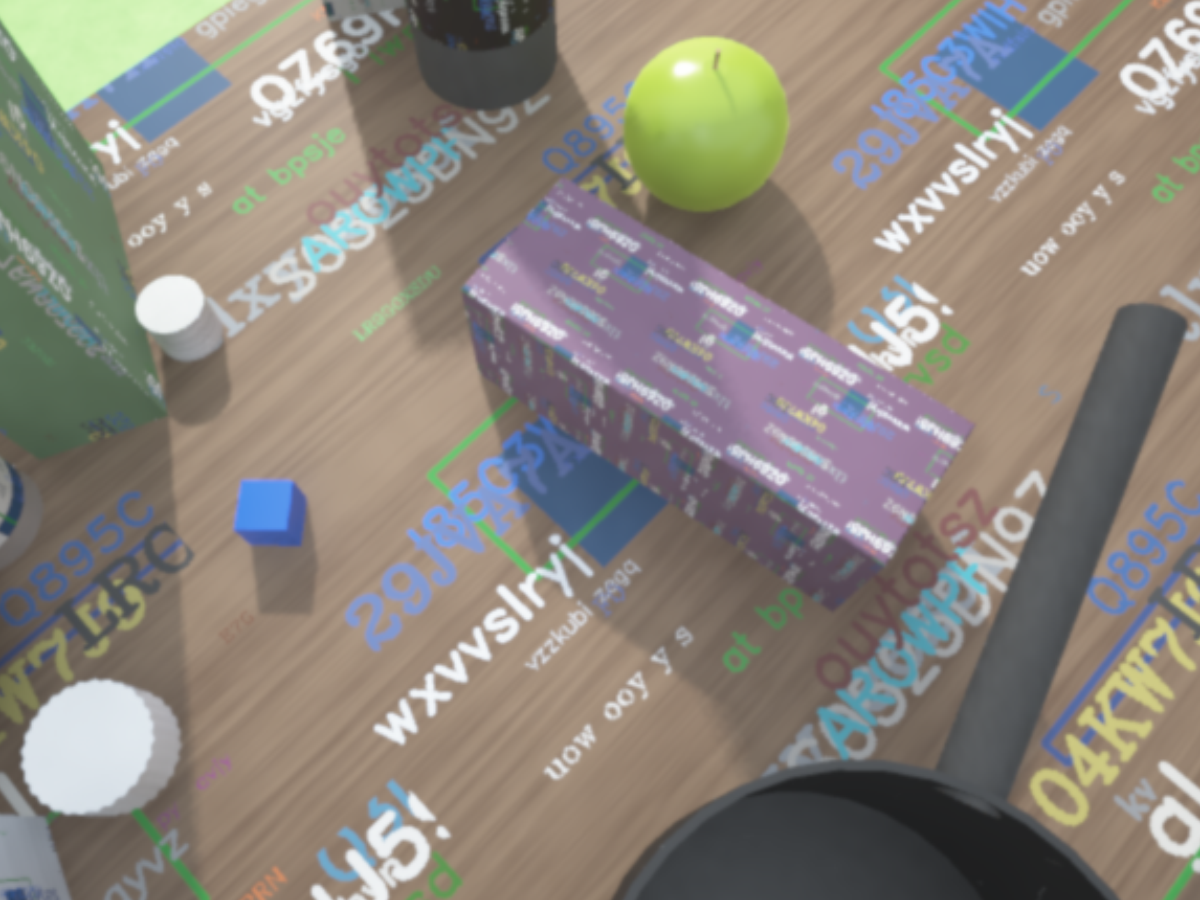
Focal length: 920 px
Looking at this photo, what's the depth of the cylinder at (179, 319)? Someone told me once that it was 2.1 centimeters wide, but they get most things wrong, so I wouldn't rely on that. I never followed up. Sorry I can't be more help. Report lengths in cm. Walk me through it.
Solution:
Actual size ~ 2.9 cm
Opposite edges: (153, 337), (206, 300)
Apparent size = sqrt((206 - 153)**2 + (337 - 300)**2) = 65 px
Distance from the camera = focal length * actual size / apparent size = 920 * 2.9 / 65 = 41.0 cm
